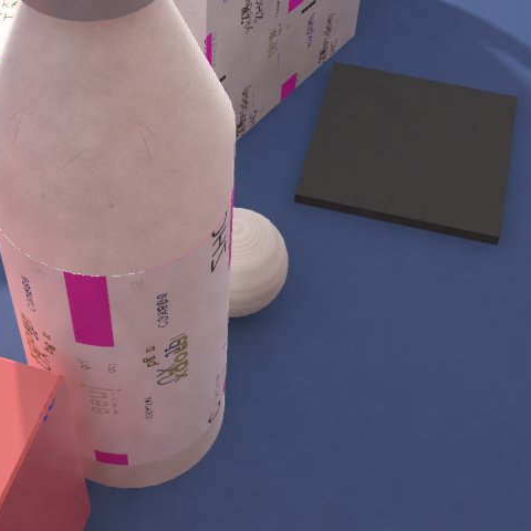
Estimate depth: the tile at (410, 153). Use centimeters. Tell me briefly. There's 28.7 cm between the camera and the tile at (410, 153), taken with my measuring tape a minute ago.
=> I'll go with the given 28.7 cm.
